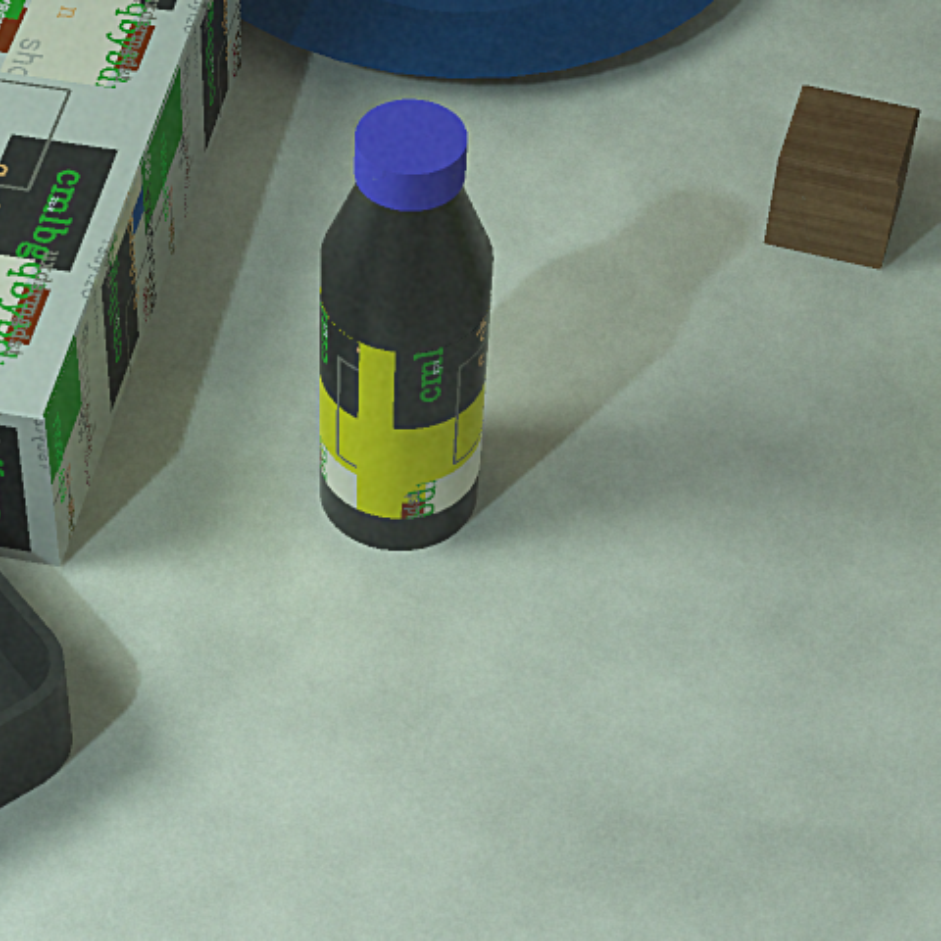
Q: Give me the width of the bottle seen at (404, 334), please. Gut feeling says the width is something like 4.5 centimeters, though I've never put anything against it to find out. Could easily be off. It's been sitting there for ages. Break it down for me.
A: Depth ≈ 77.0 cm
Opposite edges: (320, 325), (489, 325)
Apparent size = 489 − 320 = 169 px
Focal length ≈ 2760 px
True size = depth × apparent size ÷ focal length = 77.0 × 169 ÷ 2760 = 4.7 cm
